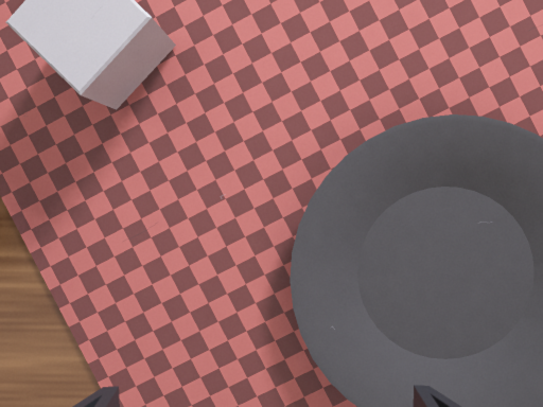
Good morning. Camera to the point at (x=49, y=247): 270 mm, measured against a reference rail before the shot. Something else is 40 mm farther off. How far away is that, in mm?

310

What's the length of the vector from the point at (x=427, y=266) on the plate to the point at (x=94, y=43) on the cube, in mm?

189

